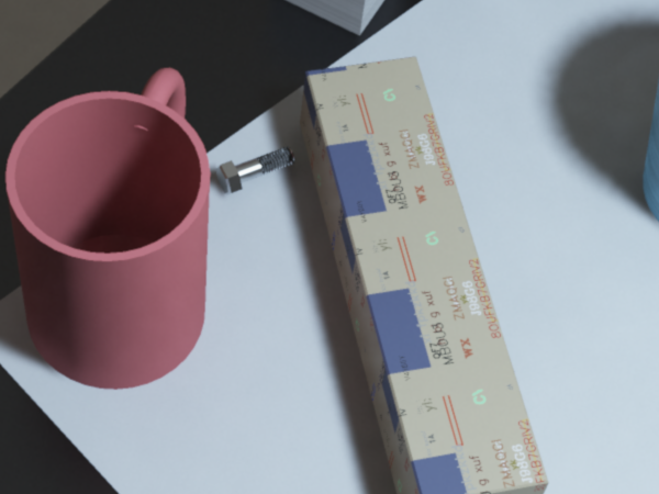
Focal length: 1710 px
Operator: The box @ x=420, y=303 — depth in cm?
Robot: 63.3 centimeters.
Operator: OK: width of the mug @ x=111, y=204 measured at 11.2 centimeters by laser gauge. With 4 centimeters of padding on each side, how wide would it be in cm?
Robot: 19.2 centimeters.
